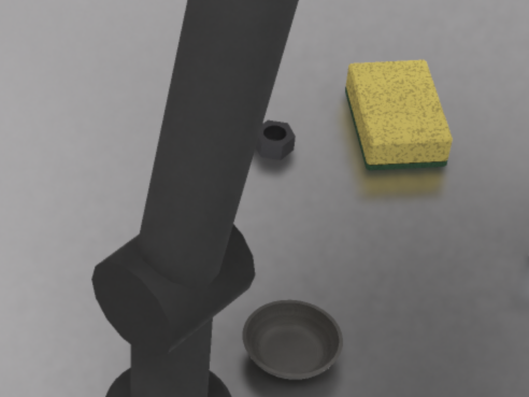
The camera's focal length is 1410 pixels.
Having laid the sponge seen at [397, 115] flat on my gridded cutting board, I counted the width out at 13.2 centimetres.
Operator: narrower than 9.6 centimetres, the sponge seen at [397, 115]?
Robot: no
